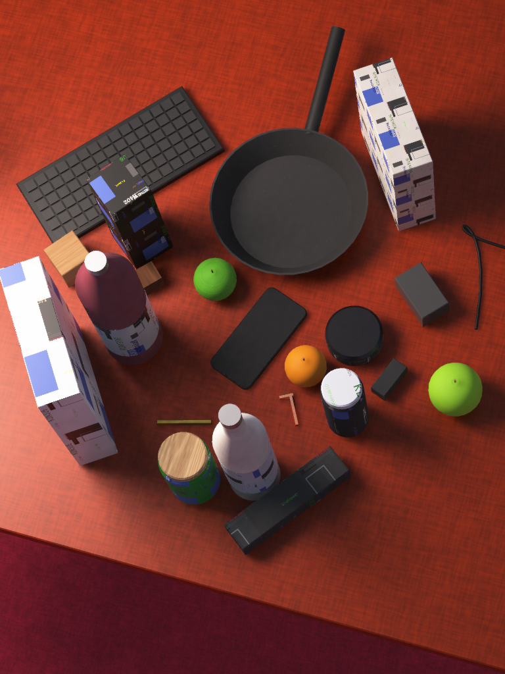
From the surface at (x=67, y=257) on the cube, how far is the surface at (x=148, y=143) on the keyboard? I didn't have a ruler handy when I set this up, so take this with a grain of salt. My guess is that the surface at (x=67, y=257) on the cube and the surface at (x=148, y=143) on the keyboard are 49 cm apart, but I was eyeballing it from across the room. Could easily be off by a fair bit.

Approximately 23 cm.

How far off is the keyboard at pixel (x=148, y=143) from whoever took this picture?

Approximately 300 cm.

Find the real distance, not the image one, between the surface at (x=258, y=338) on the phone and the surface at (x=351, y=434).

Approximately 21 cm.

